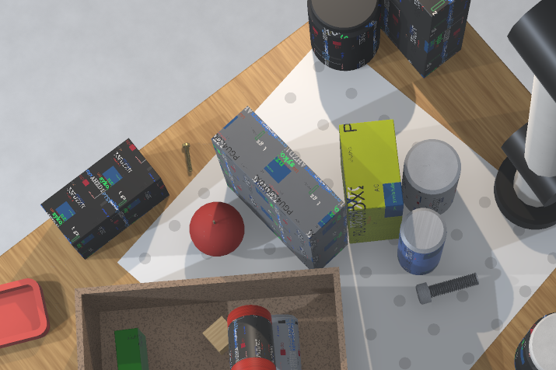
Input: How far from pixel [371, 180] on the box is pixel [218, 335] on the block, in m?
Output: Around 0.27 m.
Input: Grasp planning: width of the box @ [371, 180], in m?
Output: Close to 0.06 m.
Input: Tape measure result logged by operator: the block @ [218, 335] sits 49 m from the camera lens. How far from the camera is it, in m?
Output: 49 m can't be right. It looks like about 1.7 m.
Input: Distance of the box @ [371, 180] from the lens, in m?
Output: About 1.59 m from the camera.
